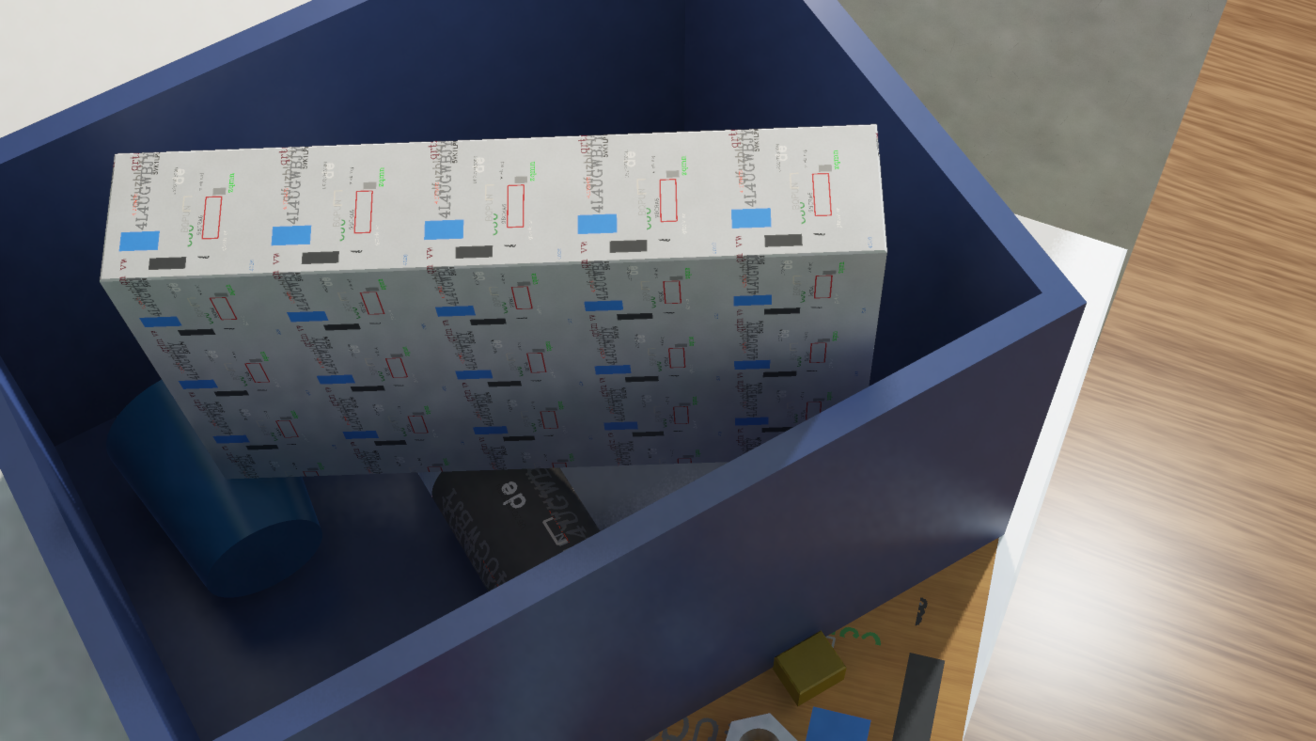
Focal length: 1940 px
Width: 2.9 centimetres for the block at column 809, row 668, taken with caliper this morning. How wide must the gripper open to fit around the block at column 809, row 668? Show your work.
Real size = 2.9 cm (given)
There's nothing to calculate: the width is 2.9 cm.
